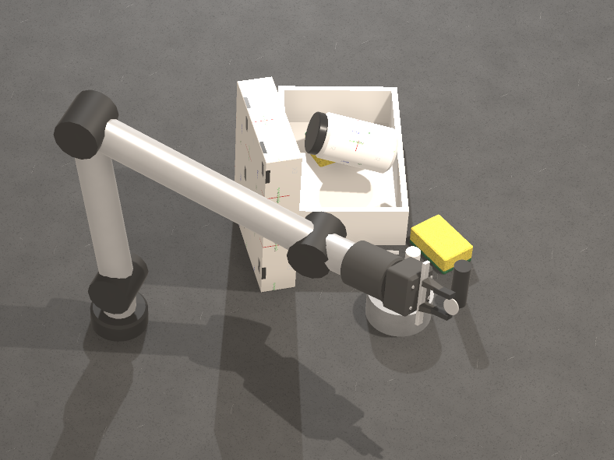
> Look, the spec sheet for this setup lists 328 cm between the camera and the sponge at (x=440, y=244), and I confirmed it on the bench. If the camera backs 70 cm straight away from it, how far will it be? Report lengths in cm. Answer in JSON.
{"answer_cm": 398}
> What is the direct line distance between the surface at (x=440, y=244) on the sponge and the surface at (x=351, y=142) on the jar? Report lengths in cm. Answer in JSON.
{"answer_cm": 22}
